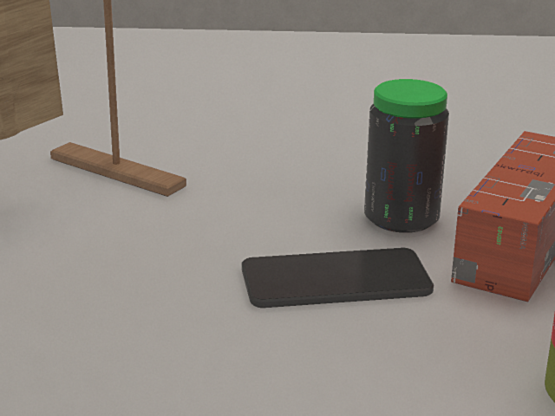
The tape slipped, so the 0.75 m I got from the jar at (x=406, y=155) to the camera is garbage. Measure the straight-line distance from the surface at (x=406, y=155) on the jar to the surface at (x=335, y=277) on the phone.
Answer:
My estimate is 0.137 m.
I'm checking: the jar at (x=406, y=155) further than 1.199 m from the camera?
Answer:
no
